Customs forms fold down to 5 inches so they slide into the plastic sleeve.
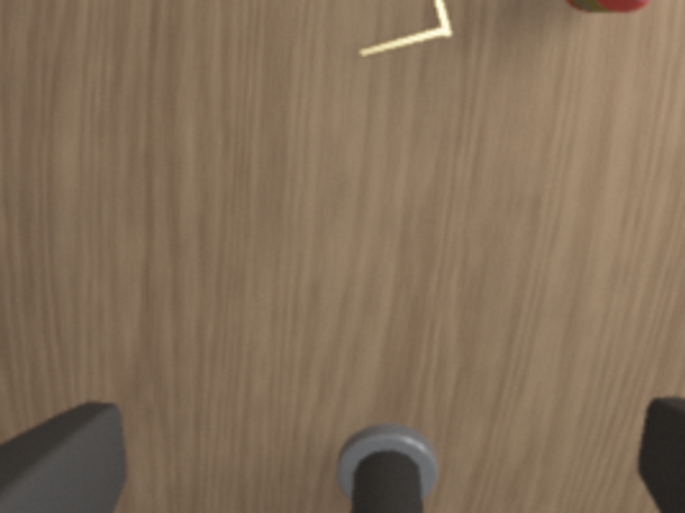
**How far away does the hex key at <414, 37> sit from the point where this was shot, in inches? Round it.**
19

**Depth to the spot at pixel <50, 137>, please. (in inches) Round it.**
21

